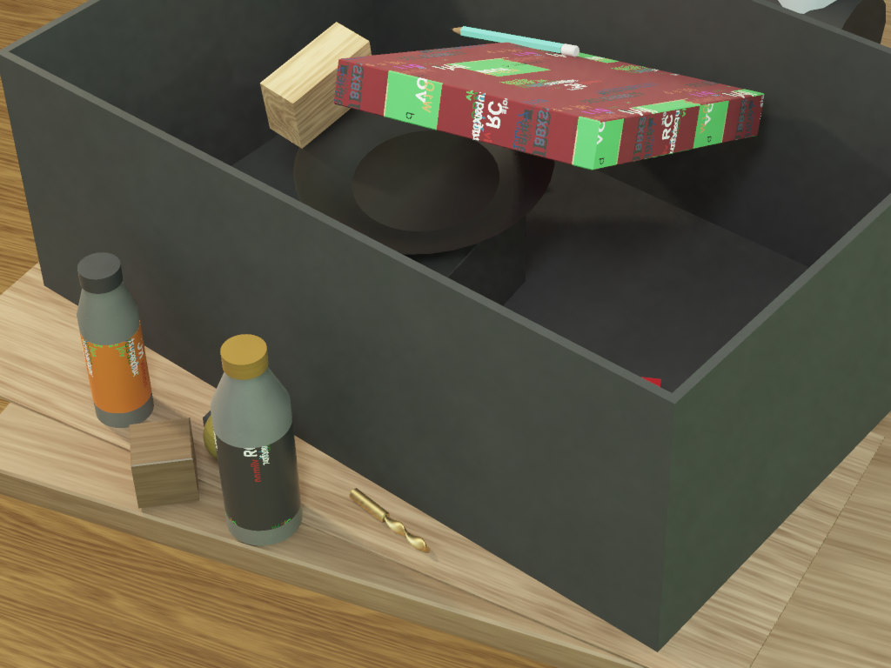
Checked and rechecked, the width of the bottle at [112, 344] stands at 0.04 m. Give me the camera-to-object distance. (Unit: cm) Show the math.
Actual size = 4.0 cm (as stated)
Endpoints: (83, 345), (142, 334)
Size in the image = √((142 − 83)² + (345 − 334)²) = 60 px
Focal length ≈ 1970 px
Distance = focal length × actual size ÷ size in the image = 1970 × 4.0 ÷ 60 = 131.3 cm
